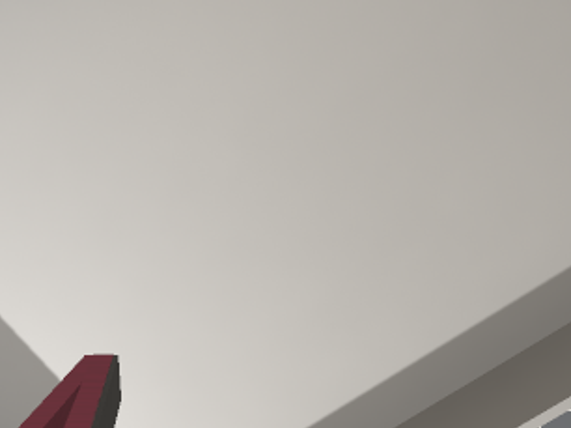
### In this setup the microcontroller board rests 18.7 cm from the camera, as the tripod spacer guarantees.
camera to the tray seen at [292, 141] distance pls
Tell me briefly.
The depth is 18.7 cm.

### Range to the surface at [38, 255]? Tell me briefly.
Its depth is about 18.3 cm.

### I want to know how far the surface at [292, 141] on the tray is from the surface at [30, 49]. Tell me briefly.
I get 8.9 cm.

